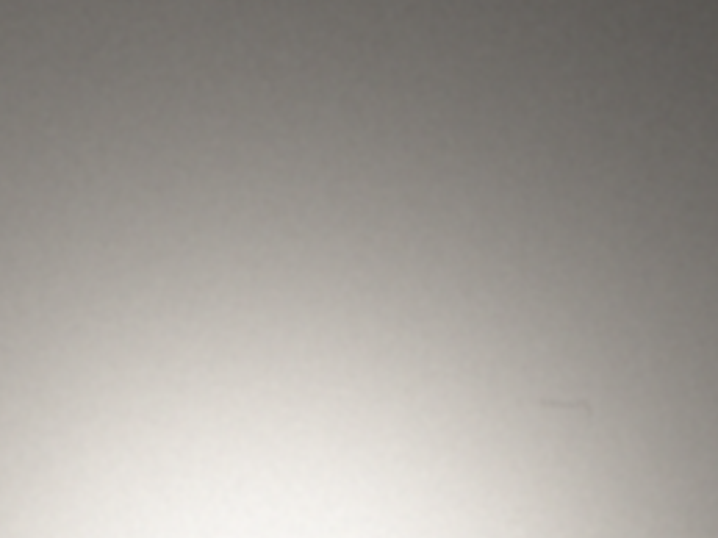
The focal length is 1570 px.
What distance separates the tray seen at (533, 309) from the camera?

12.6cm

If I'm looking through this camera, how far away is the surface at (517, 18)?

13.8cm

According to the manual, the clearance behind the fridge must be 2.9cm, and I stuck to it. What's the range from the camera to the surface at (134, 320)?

13.6cm

